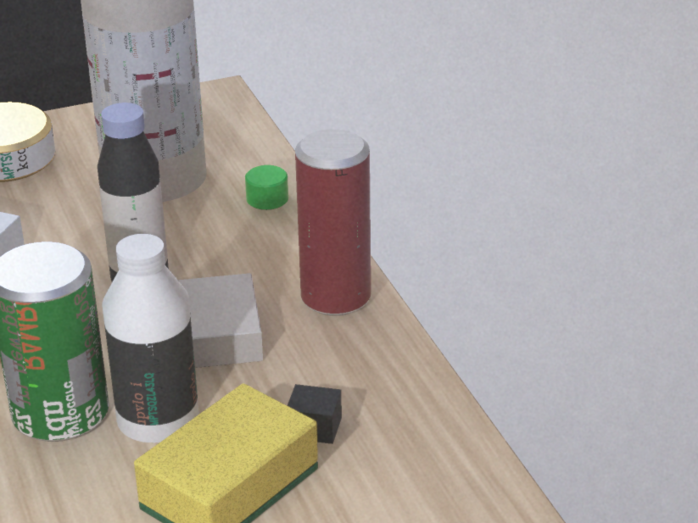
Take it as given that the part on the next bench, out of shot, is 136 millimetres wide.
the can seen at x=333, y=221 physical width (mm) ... 52
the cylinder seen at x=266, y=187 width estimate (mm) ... 35
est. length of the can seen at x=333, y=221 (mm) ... 140
